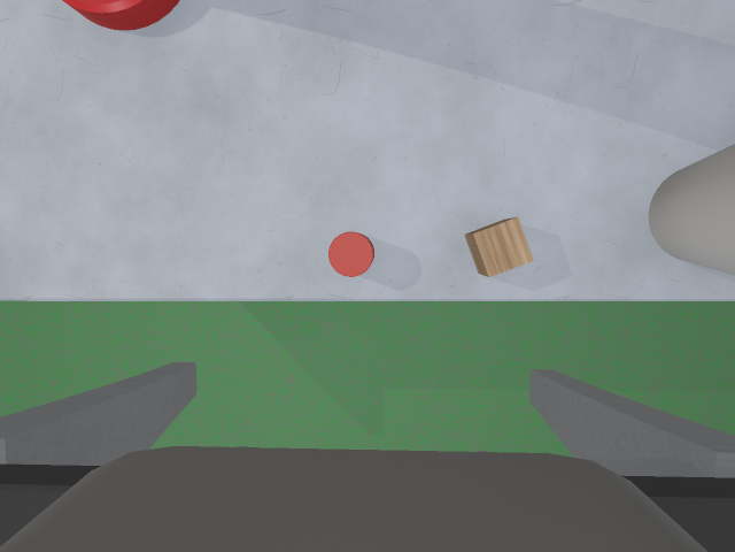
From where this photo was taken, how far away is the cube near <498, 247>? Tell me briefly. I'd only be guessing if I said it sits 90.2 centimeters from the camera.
22.5 centimeters, roughly.
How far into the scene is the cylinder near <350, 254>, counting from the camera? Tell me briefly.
Around 23 centimeters.
